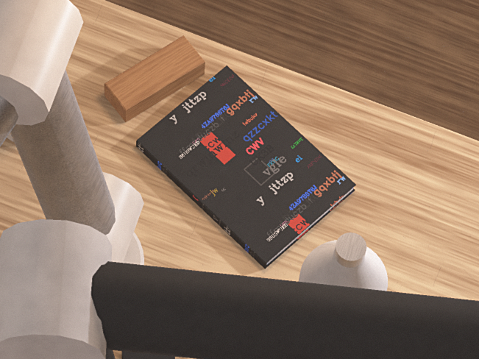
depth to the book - 2.62 metres
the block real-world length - 0.12 metres
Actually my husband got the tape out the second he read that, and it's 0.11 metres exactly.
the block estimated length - 0.11 metres
